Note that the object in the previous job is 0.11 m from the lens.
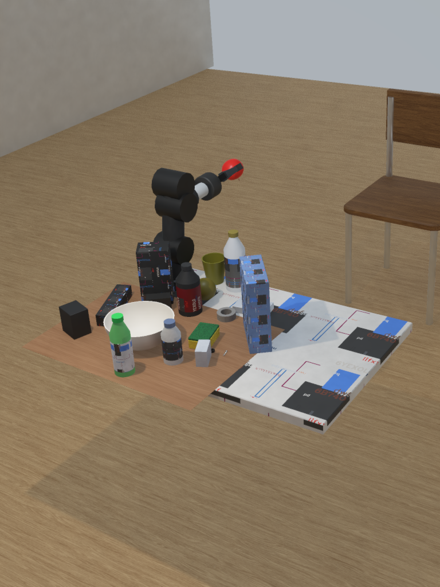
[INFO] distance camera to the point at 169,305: 2.59 m.
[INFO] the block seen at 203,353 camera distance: 2.31 m.
